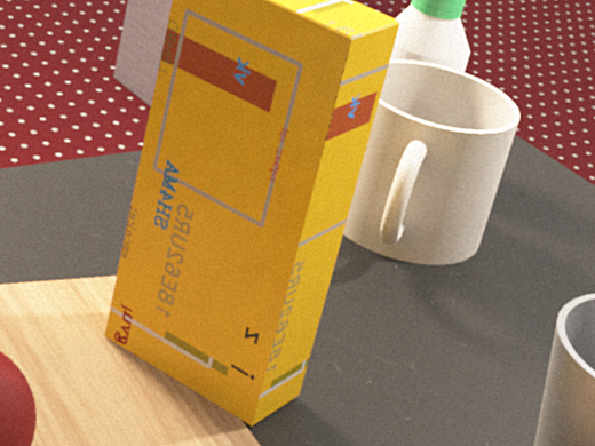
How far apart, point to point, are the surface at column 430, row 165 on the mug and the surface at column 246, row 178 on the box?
199 mm
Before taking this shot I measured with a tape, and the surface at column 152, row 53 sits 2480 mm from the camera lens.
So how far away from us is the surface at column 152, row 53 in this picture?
2480 mm
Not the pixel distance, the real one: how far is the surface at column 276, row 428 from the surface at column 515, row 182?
340 mm
